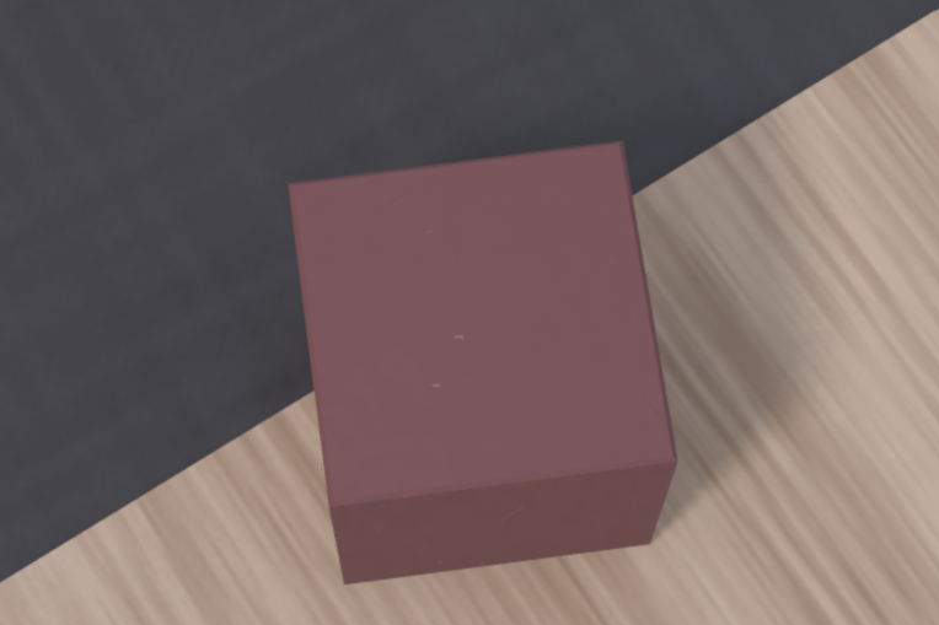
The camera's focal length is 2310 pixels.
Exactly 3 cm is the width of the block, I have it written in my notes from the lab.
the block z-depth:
20 cm
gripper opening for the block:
3 cm
